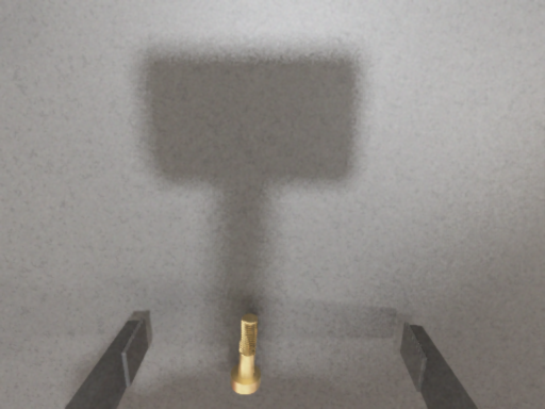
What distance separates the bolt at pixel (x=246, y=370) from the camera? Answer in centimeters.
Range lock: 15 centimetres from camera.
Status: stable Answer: 15 centimetres
